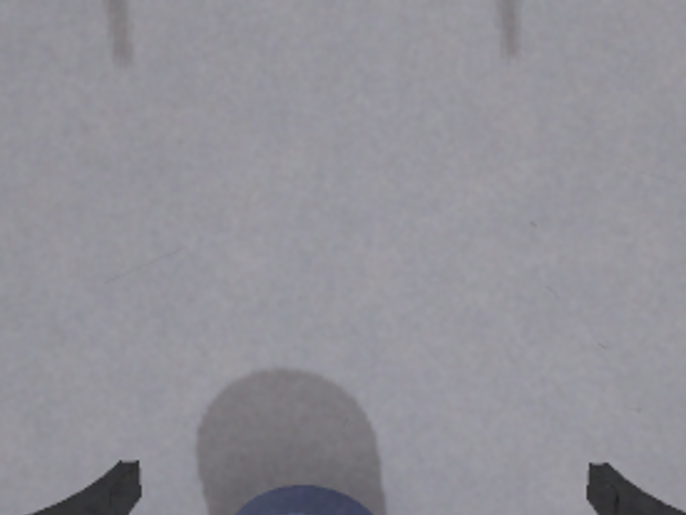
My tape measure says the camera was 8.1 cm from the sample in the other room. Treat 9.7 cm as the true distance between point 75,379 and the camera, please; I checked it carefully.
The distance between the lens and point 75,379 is 9.7 cm.
